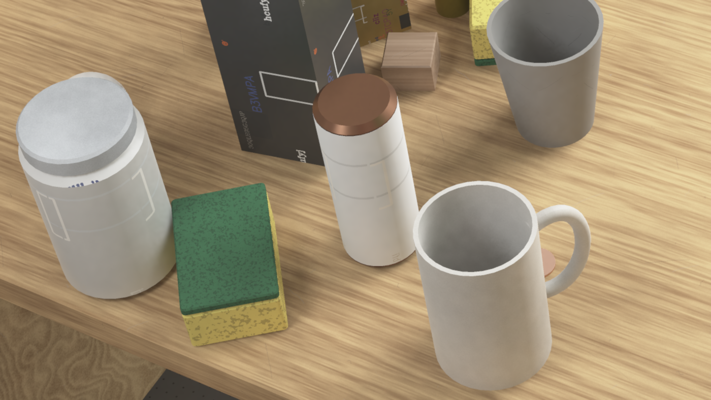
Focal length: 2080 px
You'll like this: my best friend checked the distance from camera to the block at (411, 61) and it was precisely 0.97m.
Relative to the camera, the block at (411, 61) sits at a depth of 0.97m.
